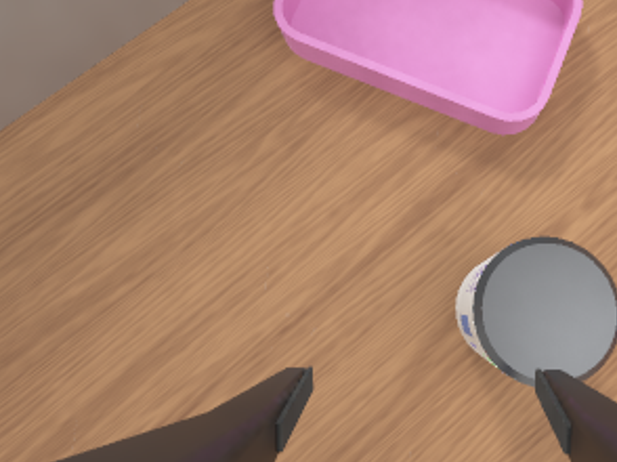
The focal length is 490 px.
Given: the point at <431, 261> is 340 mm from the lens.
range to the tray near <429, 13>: 366 mm
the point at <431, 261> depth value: 340 mm
